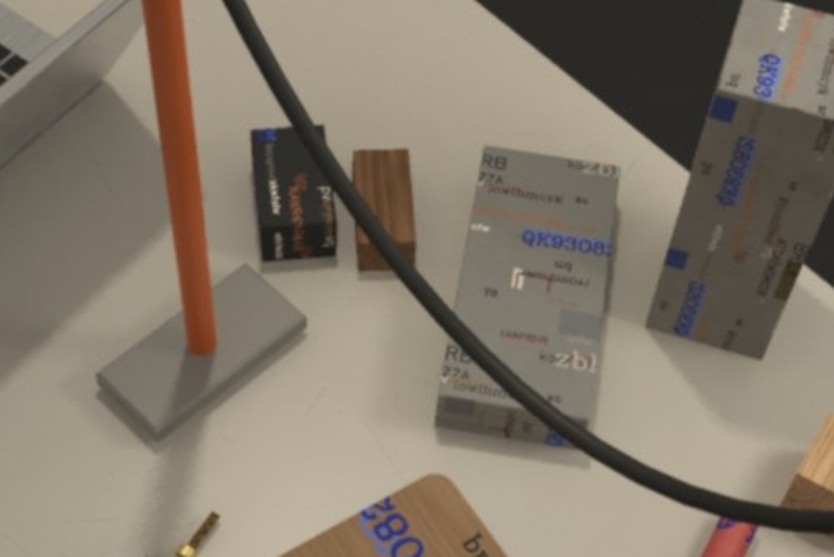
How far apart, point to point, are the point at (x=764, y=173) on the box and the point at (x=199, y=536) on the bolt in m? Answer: About 0.35 meters.
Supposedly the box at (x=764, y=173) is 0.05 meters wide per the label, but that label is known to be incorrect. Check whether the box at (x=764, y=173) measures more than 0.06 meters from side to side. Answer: Yes.
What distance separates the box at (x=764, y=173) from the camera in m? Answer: Looks like 0.82 meters.
